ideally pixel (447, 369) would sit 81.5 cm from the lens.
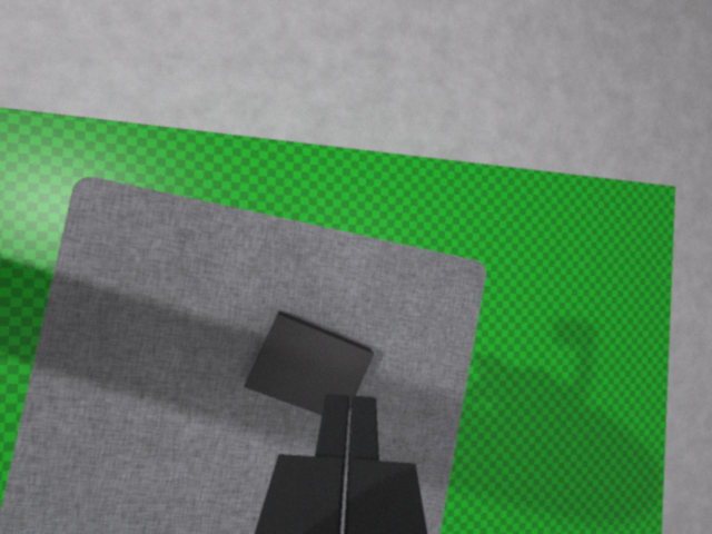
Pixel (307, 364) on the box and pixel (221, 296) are 11.6 cm apart.
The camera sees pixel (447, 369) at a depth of 36.7 cm.
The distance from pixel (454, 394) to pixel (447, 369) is 3.2 cm.
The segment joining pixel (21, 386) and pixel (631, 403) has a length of 71.9 cm.
